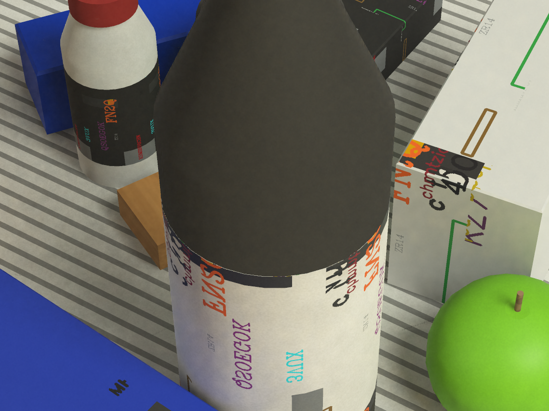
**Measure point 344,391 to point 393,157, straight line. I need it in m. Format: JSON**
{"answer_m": 0.202}

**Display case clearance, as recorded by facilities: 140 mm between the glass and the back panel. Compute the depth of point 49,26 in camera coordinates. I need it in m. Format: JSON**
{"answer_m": 0.704}

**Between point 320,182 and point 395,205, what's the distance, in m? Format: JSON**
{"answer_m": 0.18}

